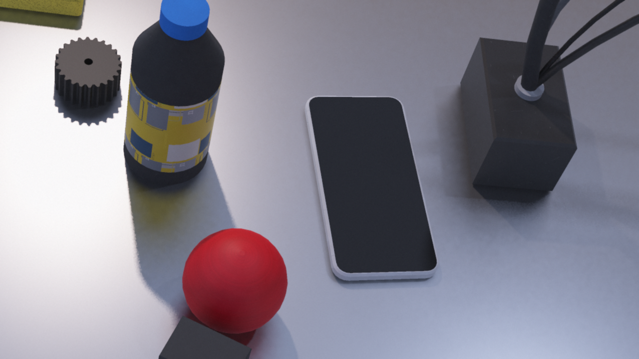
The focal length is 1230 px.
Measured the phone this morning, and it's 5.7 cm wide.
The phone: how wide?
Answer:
5.7 cm
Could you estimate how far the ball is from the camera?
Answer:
Approx. 55.3 cm
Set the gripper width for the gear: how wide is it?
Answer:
Approx. 3.5 cm
